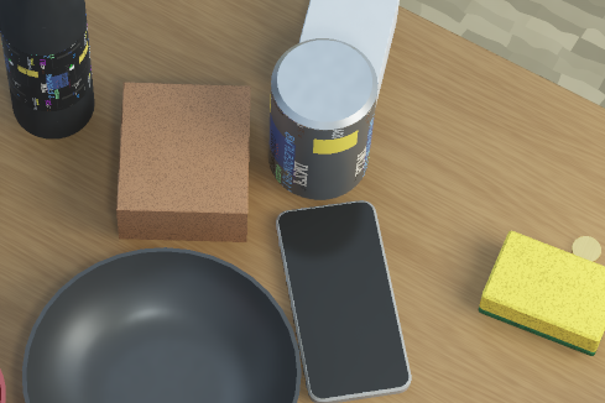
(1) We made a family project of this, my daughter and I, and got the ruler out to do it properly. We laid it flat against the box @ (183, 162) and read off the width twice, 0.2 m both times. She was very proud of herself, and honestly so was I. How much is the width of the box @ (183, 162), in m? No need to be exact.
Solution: 0.2
